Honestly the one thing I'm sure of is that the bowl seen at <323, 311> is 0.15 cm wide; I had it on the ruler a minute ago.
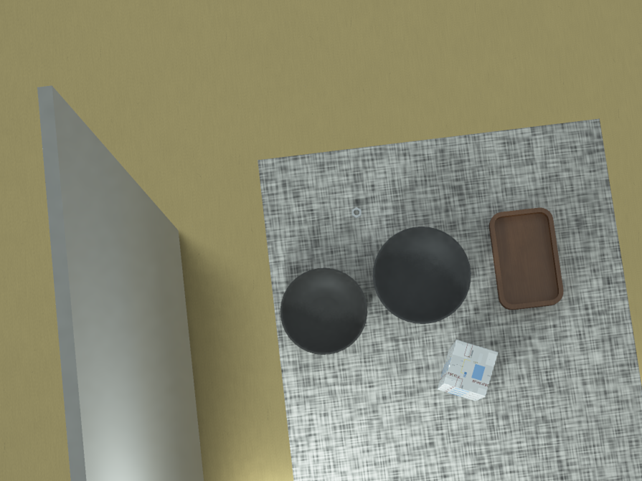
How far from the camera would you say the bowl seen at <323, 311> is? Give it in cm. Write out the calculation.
0.15 cm can't be right, so I'll go by the picture.
Actual size ≈ 14.7 cm
Edge pixels: (280, 311), (366, 311)
Size in the image = 366 - 280 = 86 px
Focal length ≈ 1330 px
Depth = focal length * actual size / size in the image = 1330 * 14.7 / 86 = 227.3 cm
